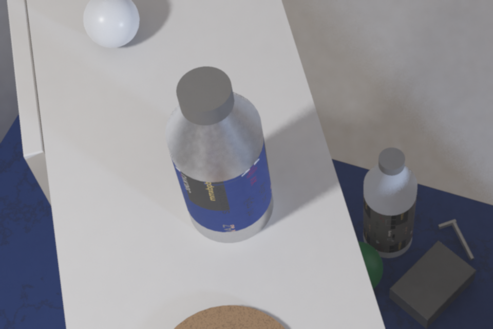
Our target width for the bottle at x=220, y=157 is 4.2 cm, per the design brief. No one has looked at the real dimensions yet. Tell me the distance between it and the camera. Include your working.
True span: about 5.4 cm
Endpoints: (172, 162), (265, 146)
Span in the image = sqrt((265 - 172)^2 + (162 - 146)^2) = 94 px
Focal length: about 960 px
Distance from the camera = focal length * true span / span in the image = 960 * 5.4 / 94 = 55.1 cm
